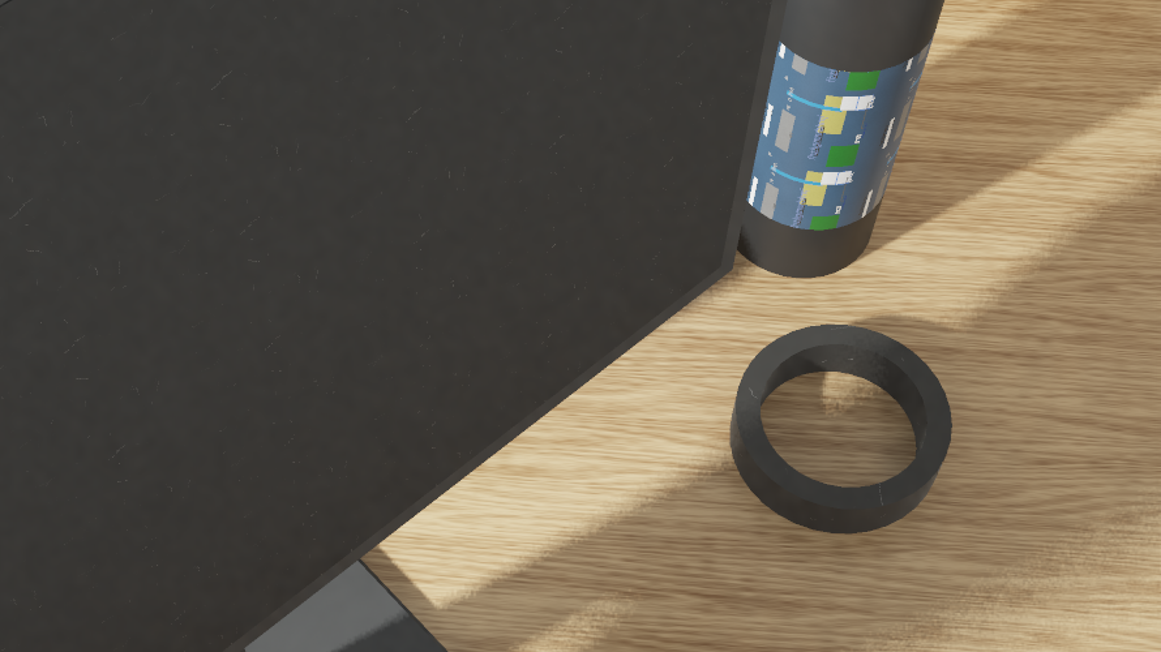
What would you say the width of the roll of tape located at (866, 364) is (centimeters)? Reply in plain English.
The span of the roll of tape located at (866, 364) from edge to edge is 9.7 centimeters.

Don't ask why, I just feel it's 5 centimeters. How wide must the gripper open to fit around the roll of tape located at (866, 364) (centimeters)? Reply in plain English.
The width of the roll of tape located at (866, 364) is 9.7 centimeters.

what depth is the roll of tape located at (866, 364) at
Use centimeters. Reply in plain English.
The roll of tape located at (866, 364) sits 82.4 centimeters from the camera.

